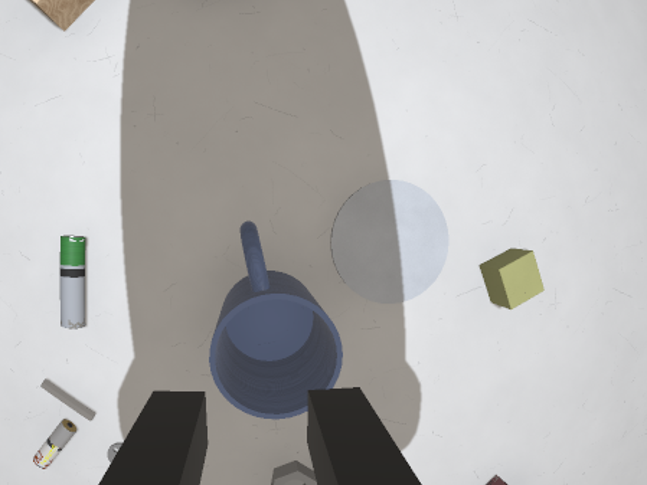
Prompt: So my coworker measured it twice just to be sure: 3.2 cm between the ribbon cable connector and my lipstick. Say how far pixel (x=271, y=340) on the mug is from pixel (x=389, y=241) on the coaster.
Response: I'd say 10.9 cm.

